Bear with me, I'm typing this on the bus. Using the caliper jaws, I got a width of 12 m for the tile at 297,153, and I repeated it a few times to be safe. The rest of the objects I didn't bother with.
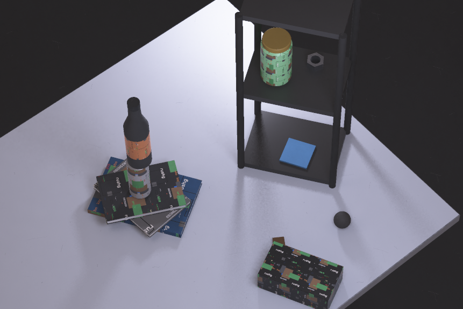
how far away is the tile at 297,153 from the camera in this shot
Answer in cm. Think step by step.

12 m can't be right, so I'll go by the picture.
Real size: about 7.3 cm
Edges: (284, 149), (311, 157)
Size in the image = sqrt((311 - 284)^2 + (157 - 149)^2) = 28 px
Focal length: about 1540 px
Depth = focal length * real size / size in the image = 1540 * 7.3 / 28 = 401.5 cm
